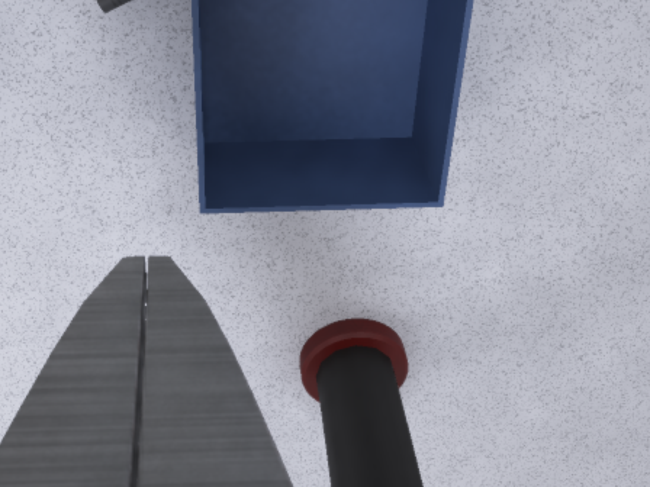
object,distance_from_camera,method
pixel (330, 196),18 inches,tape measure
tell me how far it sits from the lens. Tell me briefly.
18 inches, going by the figure you gave.
